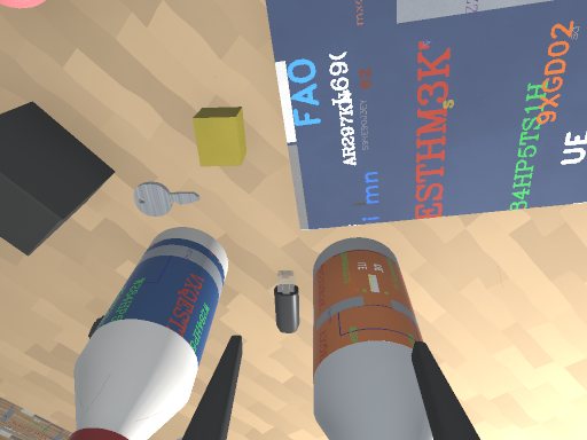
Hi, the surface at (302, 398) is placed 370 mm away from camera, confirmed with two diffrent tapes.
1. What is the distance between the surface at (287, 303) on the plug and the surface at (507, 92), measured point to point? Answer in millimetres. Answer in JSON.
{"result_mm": 195}
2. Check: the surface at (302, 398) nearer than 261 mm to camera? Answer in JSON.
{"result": false}
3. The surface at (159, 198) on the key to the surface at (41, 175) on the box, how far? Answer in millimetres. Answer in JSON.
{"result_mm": 71}
